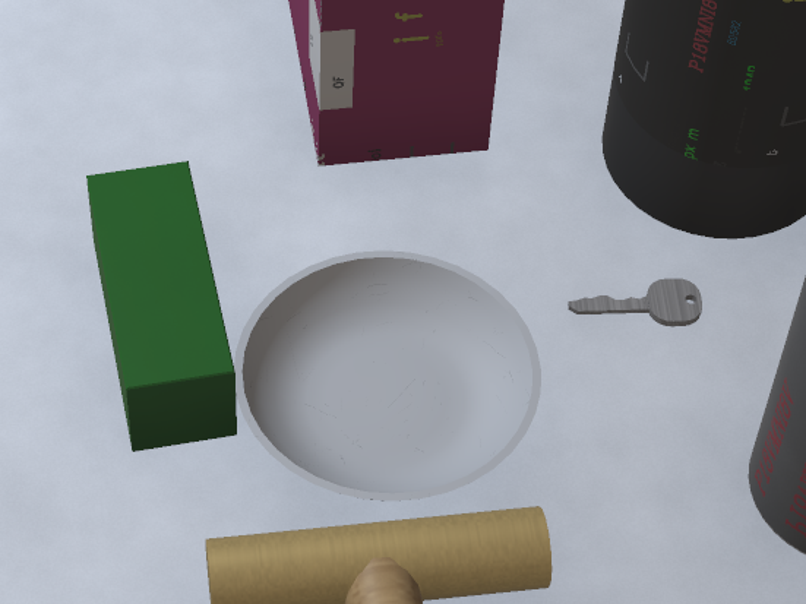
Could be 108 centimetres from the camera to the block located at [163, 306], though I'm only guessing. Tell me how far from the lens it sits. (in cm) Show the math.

Physical size: about 10.1 cm
Edges: (139, 169), (189, 442)
Apparent size = sqrt((189 - 139)^2 + (442 - 169)^2) = 278 px
Focal length: about 2240 px
Depth = focal length * physical size / apparent size = 2240 * 10.1 / 278 = 81.4 cm
